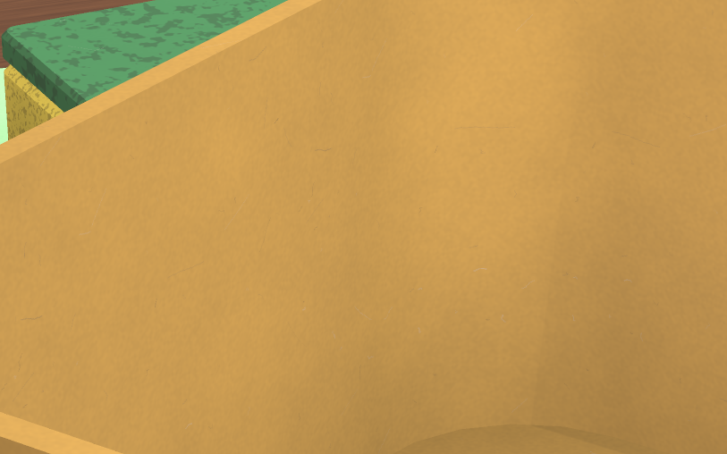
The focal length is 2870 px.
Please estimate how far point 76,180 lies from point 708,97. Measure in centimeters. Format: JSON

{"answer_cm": 10.1}

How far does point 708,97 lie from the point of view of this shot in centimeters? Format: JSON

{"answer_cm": 40.8}

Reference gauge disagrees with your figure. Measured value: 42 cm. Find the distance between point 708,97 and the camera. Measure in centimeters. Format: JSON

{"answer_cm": 42}

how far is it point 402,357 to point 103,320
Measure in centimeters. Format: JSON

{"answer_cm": 7.8}

